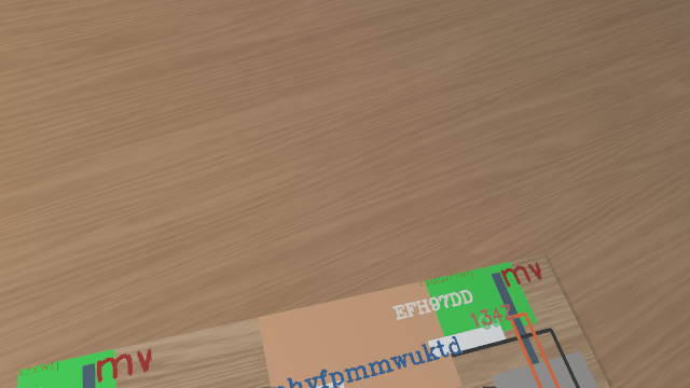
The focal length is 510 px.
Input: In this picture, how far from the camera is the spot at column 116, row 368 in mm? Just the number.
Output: 281
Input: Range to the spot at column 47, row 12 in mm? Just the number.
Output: 416
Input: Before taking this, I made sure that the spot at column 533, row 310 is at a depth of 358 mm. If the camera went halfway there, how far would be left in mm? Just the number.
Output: 179
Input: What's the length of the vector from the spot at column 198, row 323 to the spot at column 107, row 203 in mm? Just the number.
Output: 115
